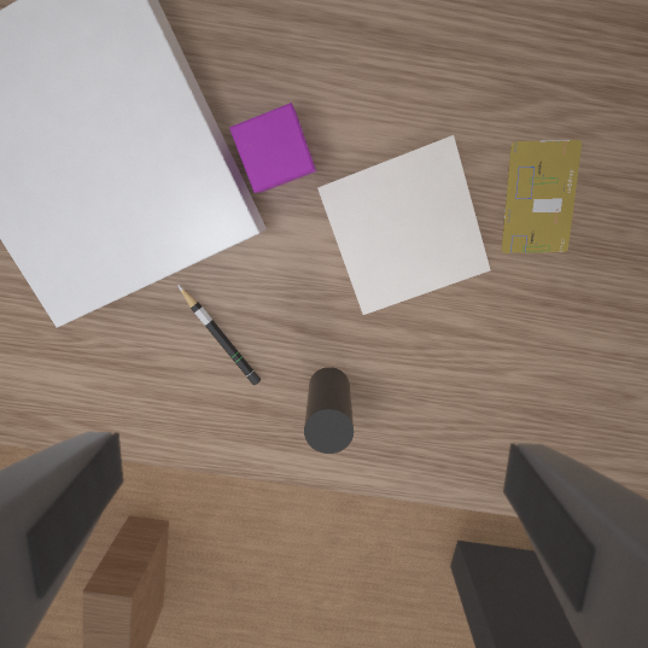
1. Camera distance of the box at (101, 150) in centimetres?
33.5 centimeters
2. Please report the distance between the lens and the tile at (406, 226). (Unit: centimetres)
37.8 centimeters
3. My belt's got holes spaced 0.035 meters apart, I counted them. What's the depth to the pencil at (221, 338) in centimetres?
40.7 centimeters
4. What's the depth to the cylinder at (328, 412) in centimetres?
34.3 centimeters
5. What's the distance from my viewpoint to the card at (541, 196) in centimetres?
37.7 centimeters
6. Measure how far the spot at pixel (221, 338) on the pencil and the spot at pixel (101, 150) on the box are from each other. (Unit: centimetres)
16.8 centimeters
